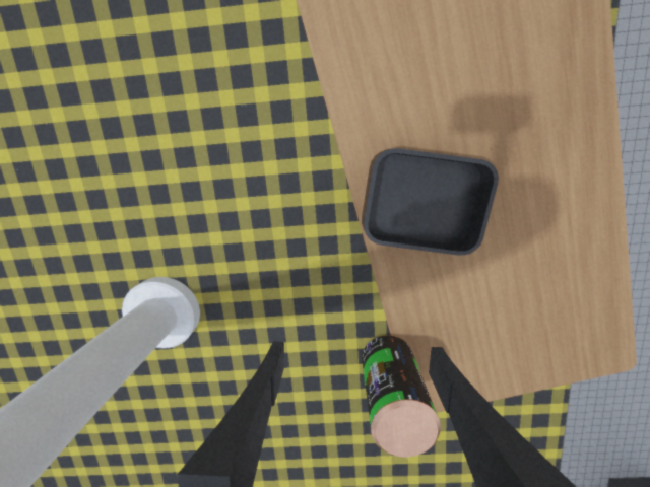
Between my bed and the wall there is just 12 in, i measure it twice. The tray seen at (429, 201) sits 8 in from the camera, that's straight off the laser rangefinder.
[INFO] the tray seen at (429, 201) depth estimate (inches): 8
